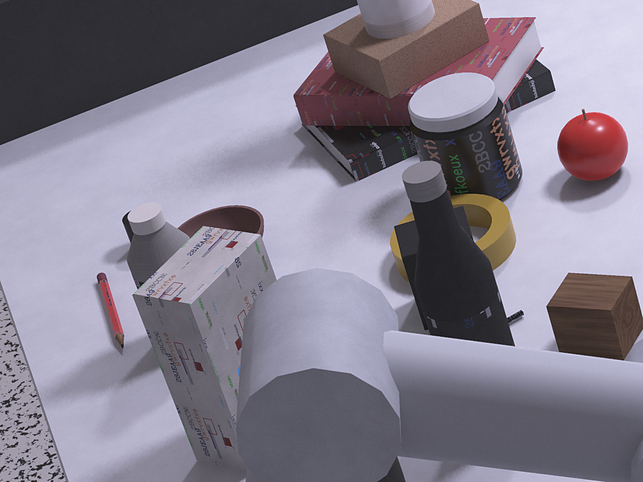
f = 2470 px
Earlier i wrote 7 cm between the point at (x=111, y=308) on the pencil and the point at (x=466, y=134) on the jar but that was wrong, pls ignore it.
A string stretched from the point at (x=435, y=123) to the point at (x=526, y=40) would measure 22 cm.
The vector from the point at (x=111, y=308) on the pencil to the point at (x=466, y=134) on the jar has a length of 36 cm.
